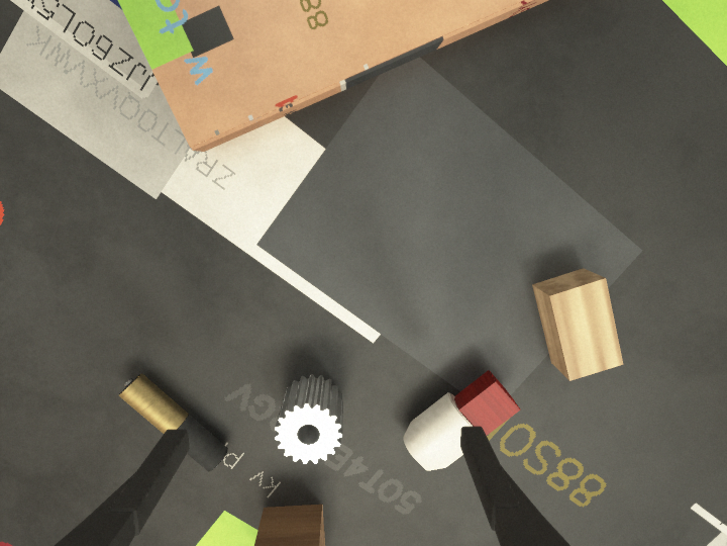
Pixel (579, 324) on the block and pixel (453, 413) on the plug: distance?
53 millimetres

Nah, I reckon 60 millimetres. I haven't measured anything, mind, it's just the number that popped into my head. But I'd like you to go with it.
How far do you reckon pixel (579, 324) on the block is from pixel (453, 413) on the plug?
53 millimetres

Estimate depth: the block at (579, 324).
152 millimetres

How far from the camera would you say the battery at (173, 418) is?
162 millimetres

